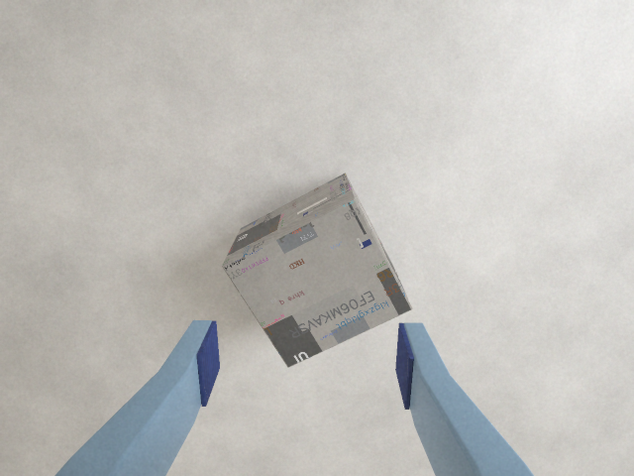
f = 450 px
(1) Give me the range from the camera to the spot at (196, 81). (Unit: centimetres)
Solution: 26.3 cm
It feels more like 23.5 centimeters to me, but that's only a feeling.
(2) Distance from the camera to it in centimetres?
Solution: 26.3 cm
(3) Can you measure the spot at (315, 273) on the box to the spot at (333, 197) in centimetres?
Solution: 4.1 cm
